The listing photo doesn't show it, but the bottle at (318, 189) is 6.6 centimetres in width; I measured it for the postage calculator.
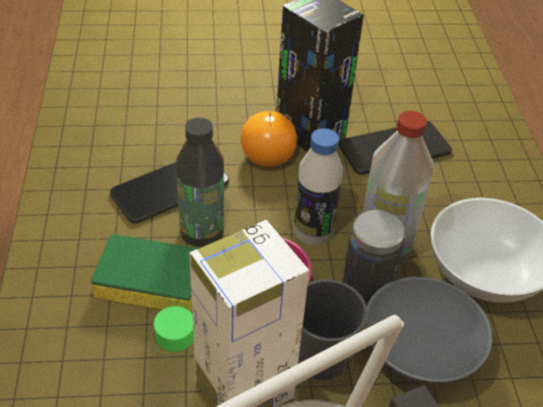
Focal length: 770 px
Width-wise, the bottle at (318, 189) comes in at 6.6 centimetres.
